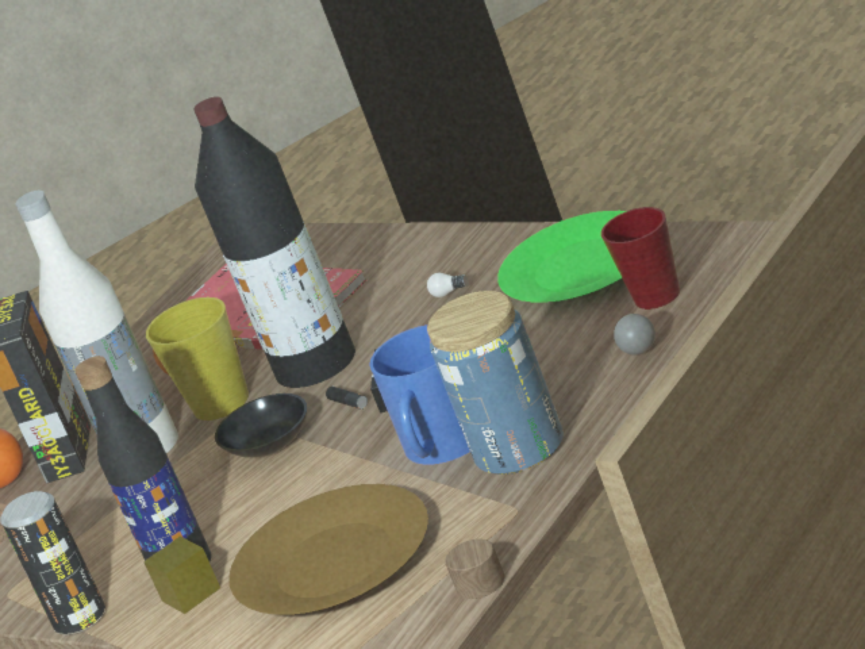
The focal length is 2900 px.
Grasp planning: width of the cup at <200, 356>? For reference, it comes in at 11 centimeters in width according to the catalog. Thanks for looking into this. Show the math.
True size ≈ 11.0 cm (given)
No estimate is needed, so the answer is 11.0 cm.
